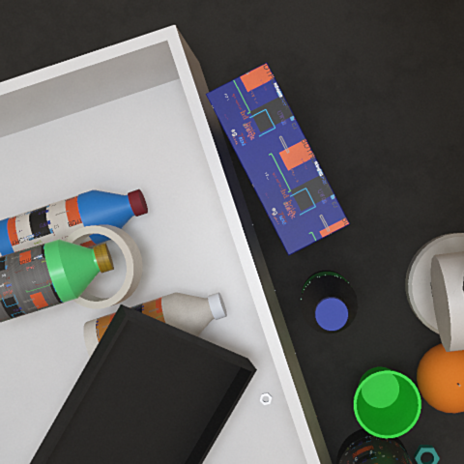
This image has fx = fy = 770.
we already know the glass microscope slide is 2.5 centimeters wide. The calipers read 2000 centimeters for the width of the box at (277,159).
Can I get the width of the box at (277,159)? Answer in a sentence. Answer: It looks closer to 6.3 centimeters, so I'd double-check that 2000 centimeters.
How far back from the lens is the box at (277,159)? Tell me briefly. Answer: Looks like 71.3 centimeters.
